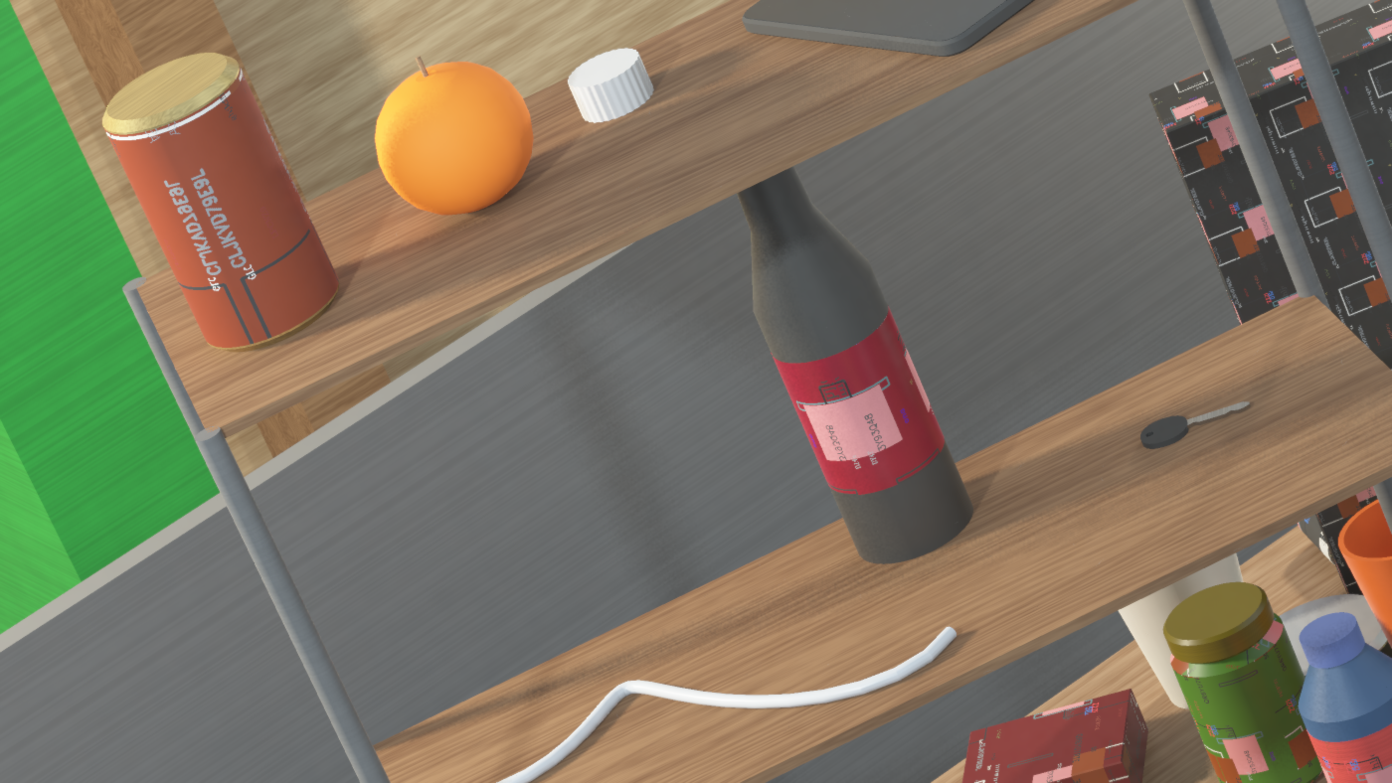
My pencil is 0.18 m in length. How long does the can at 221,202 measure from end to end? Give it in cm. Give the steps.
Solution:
Depth ~ 274.5 cm
Opposite edges: (157, 67), (287, 338)
Span in pixels = sqrt((287 - 157)**2 + (338 - 67)**2) = 301 px
Focal length ~ 6150 px
Actual span = depth * span in pixels / focal length = 274.5 * 301 / 6150 = 13.4 cm
